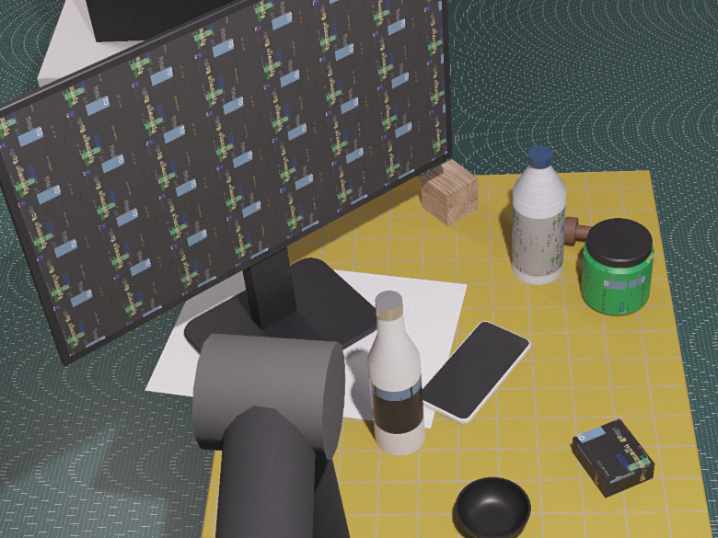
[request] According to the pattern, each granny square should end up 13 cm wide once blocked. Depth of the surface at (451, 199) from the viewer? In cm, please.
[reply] 183 cm
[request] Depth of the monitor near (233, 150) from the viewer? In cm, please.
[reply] 151 cm
